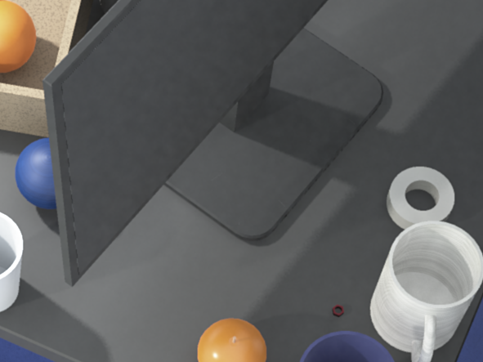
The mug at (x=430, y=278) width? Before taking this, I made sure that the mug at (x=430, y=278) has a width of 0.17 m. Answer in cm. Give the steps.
Actual size = 17.0 cm (your figure)
Answer: 17.0 cm
